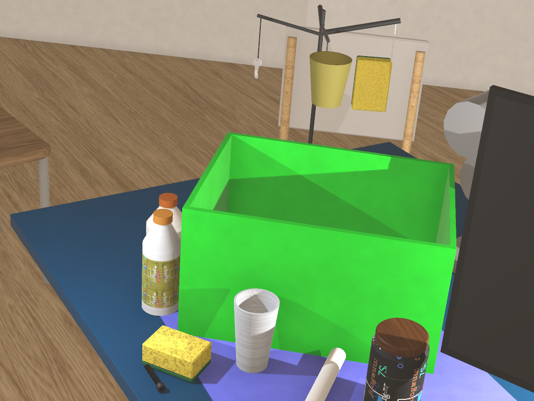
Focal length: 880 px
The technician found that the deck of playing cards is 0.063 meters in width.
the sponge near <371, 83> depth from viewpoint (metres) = 1.86
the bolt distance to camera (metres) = 1.25
